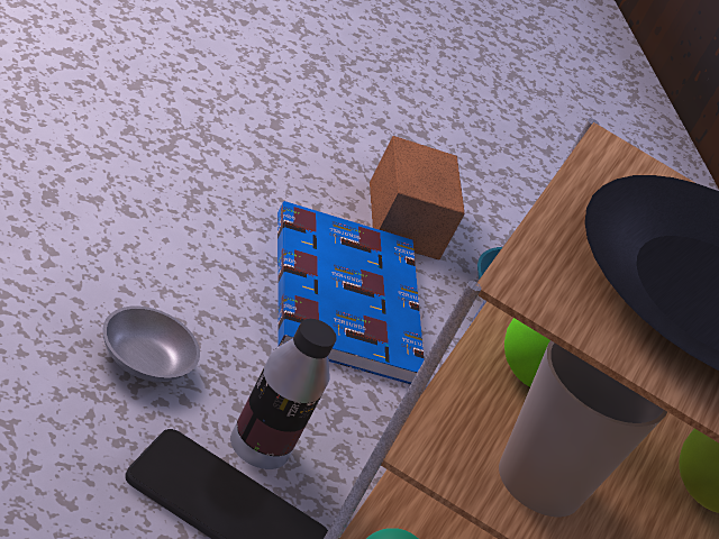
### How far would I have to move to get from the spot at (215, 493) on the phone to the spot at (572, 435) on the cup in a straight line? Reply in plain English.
Between the spot at (215, 493) on the phone and the spot at (572, 435) on the cup, the distance is 0.31 m.

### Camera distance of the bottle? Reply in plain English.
Relative to the camera, the bottle sits at a depth of 1.45 m.

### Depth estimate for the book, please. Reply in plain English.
The z-distance from the camera to the book is 1.69 m.

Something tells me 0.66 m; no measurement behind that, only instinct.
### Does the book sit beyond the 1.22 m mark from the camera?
yes

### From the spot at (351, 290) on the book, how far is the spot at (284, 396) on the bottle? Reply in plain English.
The spot at (351, 290) on the book and the spot at (284, 396) on the bottle are 0.26 m apart.

